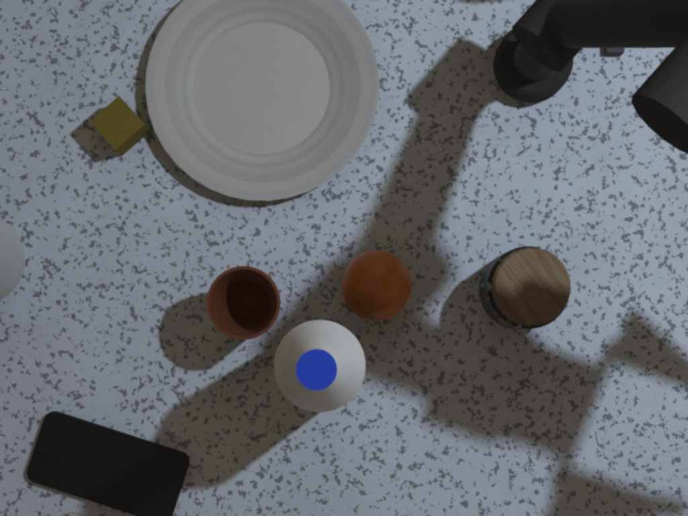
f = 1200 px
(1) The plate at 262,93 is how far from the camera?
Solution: 1185mm, roughly.
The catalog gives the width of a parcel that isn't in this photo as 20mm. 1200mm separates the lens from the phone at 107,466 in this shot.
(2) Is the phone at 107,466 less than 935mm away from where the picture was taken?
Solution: no
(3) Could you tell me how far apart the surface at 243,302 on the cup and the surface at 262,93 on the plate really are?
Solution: 216mm
